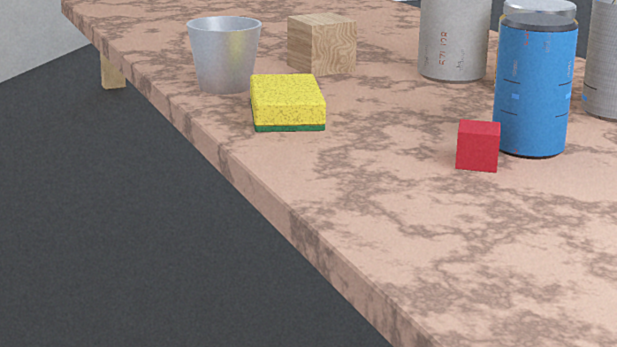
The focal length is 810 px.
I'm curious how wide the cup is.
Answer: 7 centimetres
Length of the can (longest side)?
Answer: 12.9 centimetres
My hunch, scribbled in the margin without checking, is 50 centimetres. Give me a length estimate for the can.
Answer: 12.9 centimetres
